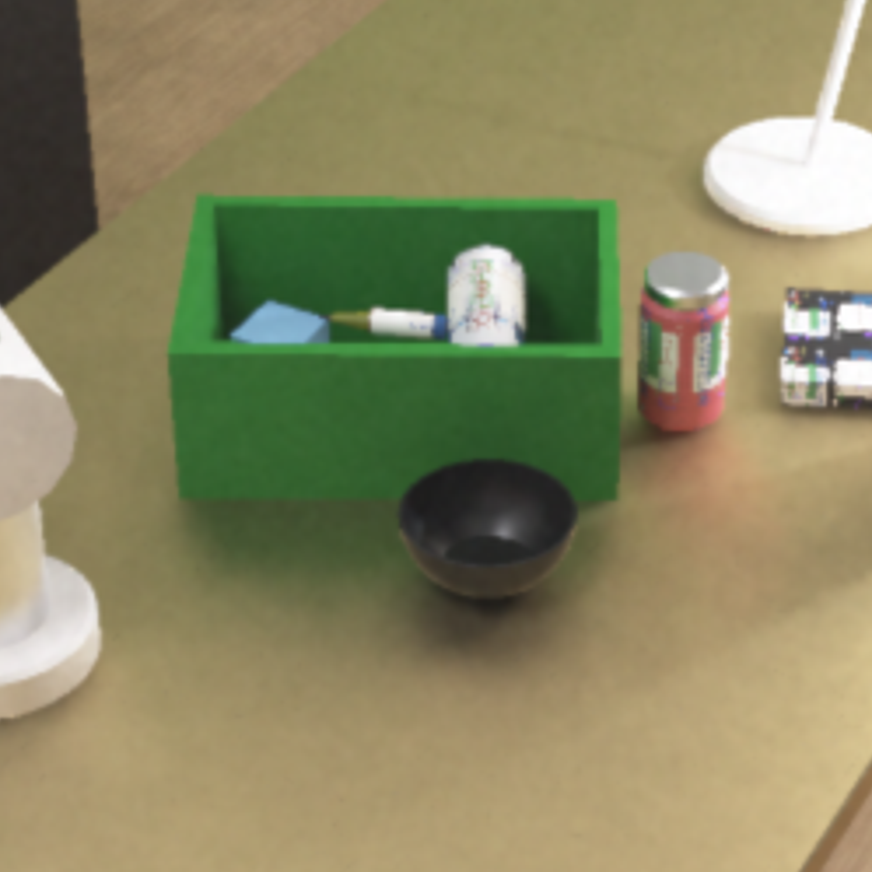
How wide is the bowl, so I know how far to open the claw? About 0.11 m
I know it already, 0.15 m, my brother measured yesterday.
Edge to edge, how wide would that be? 0.15 m
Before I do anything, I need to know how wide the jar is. About 0.08 m
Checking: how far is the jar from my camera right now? About 2.7 m
